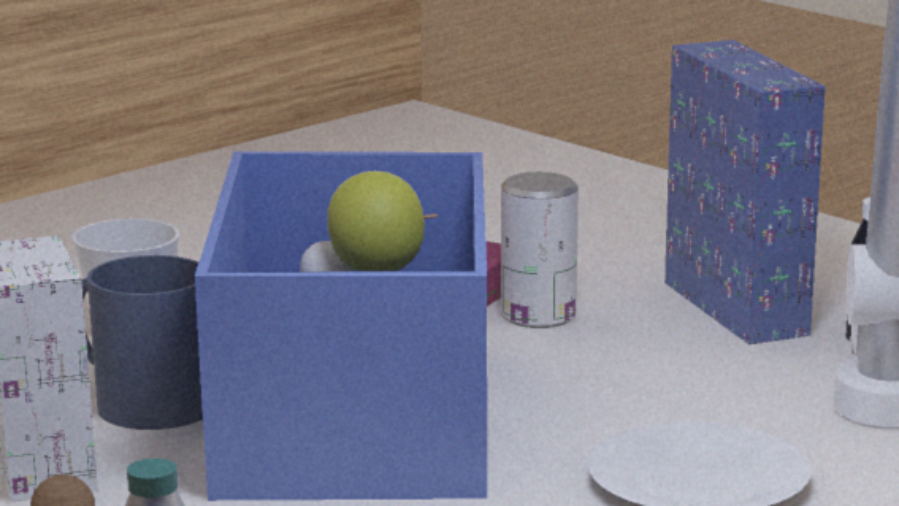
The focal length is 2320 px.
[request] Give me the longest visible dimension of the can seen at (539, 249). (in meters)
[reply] ~0.13 m
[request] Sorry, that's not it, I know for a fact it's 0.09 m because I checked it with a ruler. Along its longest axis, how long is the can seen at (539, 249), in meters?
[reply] 0.09 m
